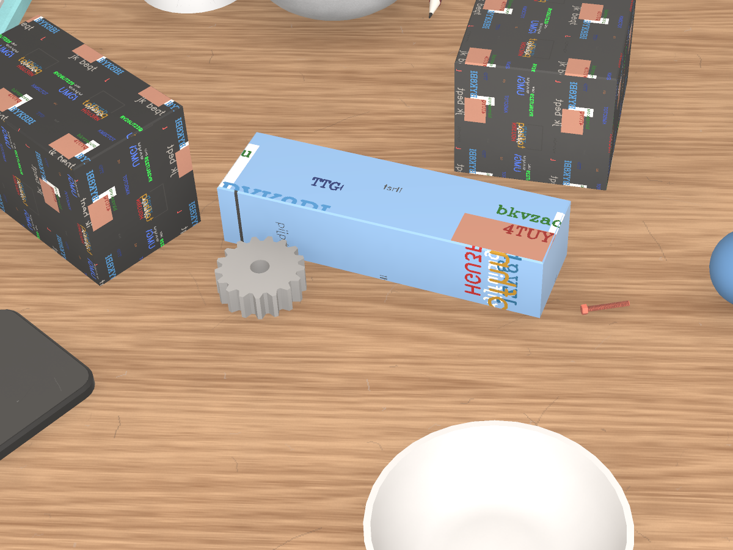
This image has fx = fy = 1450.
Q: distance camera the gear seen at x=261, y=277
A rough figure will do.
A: 29 inches.
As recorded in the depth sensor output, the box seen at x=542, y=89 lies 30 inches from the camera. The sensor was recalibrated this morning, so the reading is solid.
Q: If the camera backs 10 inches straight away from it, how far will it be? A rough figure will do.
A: 40 inches.
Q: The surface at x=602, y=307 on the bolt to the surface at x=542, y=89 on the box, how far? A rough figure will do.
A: 5 inches.
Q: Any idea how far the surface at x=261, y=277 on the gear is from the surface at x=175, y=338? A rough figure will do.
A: 2 inches.
